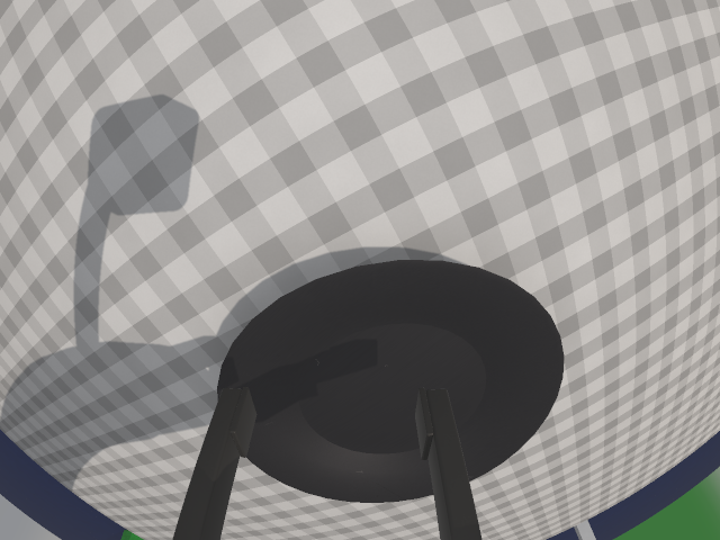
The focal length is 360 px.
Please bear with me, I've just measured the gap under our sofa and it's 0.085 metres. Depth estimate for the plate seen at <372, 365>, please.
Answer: 0.167 metres
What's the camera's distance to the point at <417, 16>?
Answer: 0.105 metres
